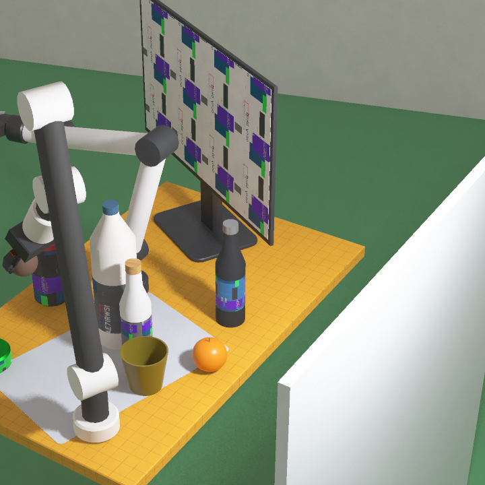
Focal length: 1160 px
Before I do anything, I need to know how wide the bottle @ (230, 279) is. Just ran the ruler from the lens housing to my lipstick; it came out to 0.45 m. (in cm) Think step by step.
Distance from the camera ~ 228.4 cm
Endpoints: (215, 273), (245, 273)
Size in the image = 245 - 215 = 30 px
True size = distance from the camera * size in the image / focal length = 228.4 * 30 / 1160 = 5.9 cm
